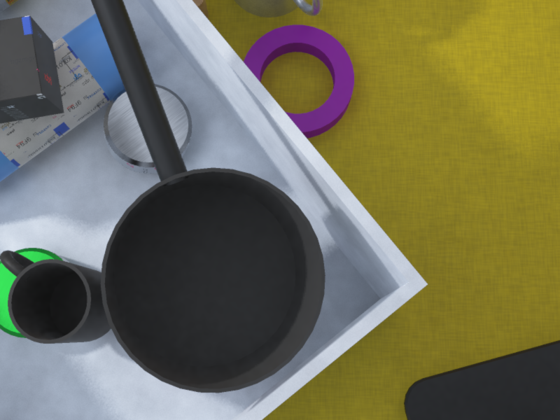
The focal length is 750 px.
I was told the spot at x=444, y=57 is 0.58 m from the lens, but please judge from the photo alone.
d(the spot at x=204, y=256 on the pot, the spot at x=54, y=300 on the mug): 0.15 m
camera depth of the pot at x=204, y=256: 0.66 m
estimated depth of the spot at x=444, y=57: 0.79 m
